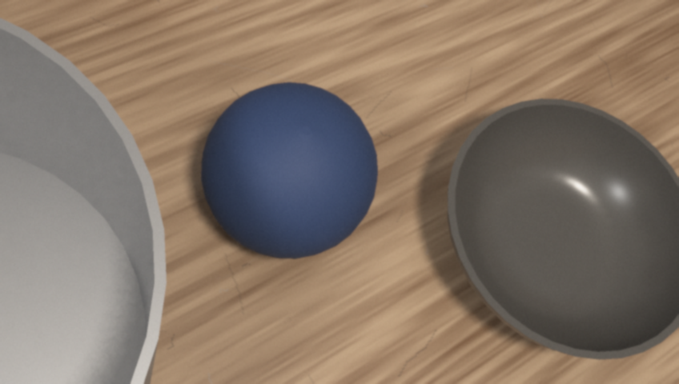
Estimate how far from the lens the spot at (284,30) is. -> about 353 millimeters
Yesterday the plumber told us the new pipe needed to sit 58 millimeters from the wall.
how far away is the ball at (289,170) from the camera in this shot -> about 255 millimeters
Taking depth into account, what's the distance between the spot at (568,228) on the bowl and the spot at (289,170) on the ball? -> about 150 millimeters
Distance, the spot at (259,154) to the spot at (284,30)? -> about 115 millimeters
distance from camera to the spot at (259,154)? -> about 256 millimeters
